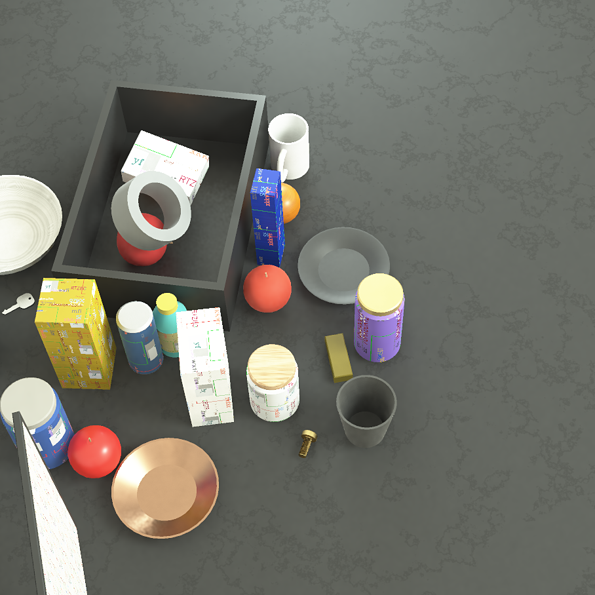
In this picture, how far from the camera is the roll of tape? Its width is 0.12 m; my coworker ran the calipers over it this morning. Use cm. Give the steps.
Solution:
True size ≈ 12.0 cm (given)
Opposite edges: (117, 229), (184, 191)
Size in the image = √((184 − 117)² + (229 − 191)²) = 77 px
Focal length ≈ 1190 px
Depth = focal length × true size / size in the image = 1190 × 12.0 / 77 = 185.5 cm
